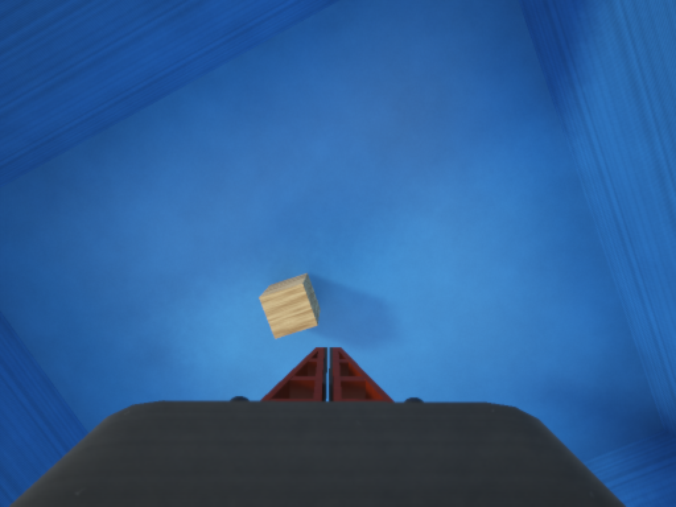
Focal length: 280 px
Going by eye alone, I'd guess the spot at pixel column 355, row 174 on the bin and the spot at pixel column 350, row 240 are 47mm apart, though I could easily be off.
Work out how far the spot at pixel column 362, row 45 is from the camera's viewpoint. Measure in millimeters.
134mm.
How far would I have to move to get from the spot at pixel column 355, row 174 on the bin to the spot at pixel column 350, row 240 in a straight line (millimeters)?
34mm.
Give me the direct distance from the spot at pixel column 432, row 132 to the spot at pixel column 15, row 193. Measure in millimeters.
218mm.
